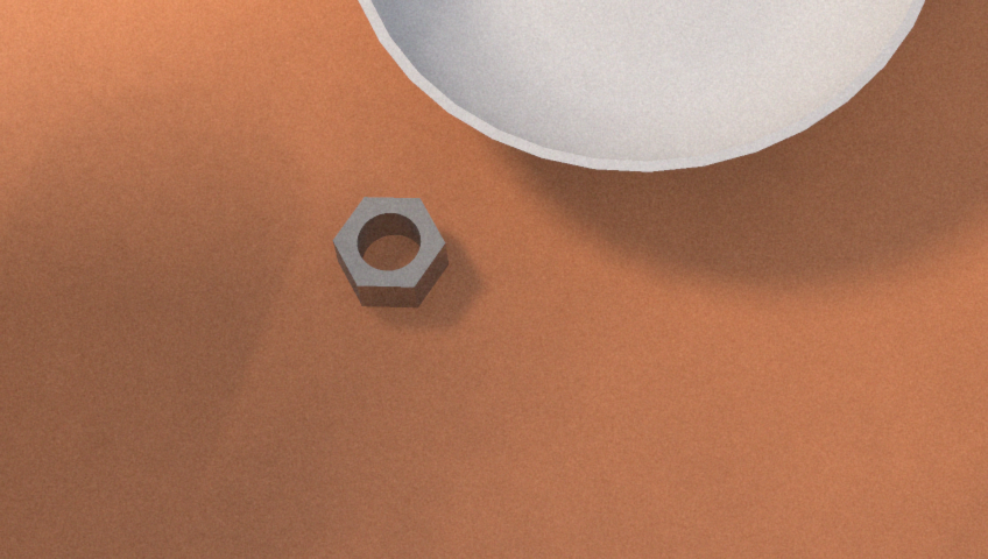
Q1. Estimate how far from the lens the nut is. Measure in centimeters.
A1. 79.5 cm

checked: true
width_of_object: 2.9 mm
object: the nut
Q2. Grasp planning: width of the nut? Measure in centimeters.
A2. 2.9 mm can't be right. It looks like about 2.9 cm.

